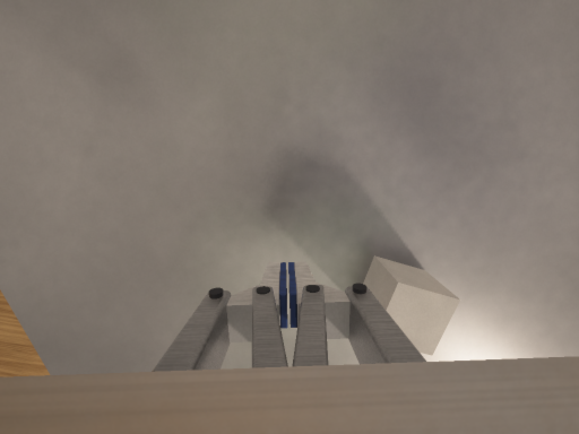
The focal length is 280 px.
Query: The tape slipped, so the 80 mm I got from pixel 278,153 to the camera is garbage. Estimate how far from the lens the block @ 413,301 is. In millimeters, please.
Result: Roughly 136 mm from the viewpoint.
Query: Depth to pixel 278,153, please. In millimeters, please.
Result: About 149 mm from the camera.
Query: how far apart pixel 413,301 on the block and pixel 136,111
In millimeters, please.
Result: Just about 169 mm.
